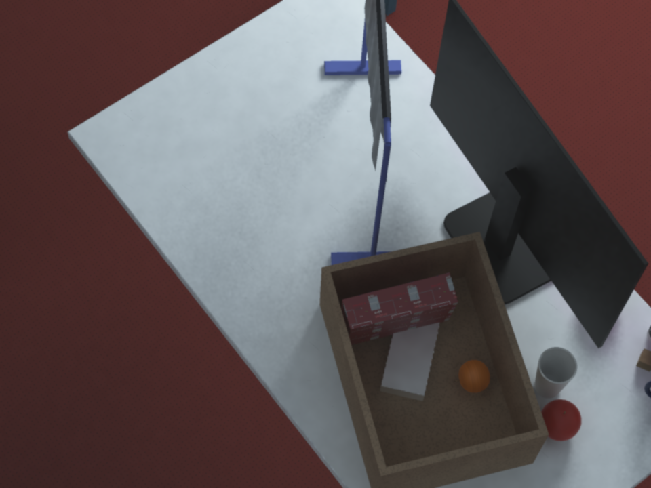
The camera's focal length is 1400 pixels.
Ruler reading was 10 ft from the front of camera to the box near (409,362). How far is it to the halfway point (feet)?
5 ft.

